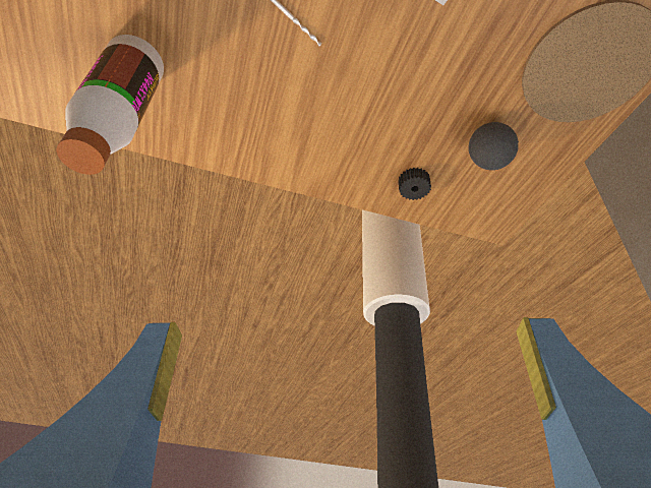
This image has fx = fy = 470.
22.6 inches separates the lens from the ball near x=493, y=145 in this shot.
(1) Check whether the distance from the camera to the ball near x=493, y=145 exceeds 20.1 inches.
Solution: yes
